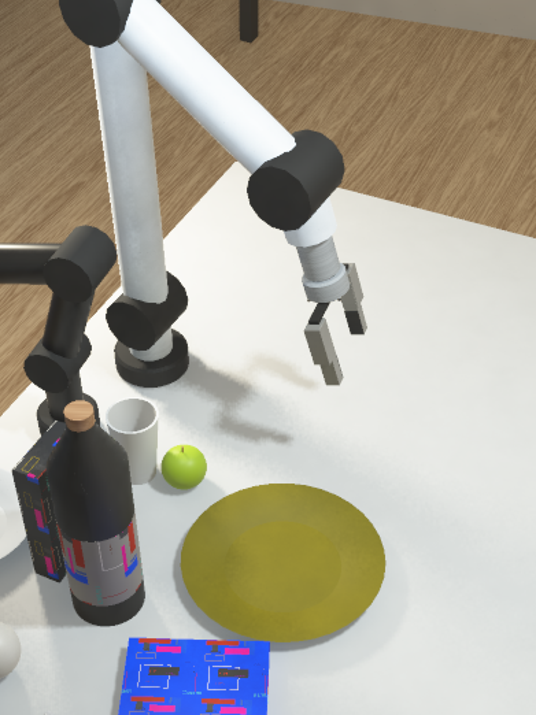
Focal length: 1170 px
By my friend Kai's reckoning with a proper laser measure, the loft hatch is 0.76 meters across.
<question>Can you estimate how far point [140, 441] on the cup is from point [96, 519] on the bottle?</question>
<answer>The distance from point [96, 519] on the bottle to point [140, 441] on the cup is 0.25 meters.</answer>
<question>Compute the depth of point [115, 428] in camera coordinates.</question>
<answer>The scene depth at point [115, 428] is 1.52 meters.</answer>
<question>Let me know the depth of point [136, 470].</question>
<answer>The scene depth at point [136, 470] is 1.51 meters.</answer>
